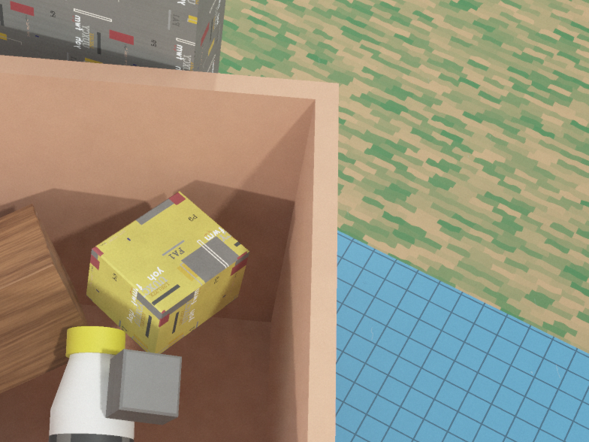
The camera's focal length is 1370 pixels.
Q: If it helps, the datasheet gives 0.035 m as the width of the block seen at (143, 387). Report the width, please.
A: 0.035 m wide.
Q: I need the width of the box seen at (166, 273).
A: 0.074 m
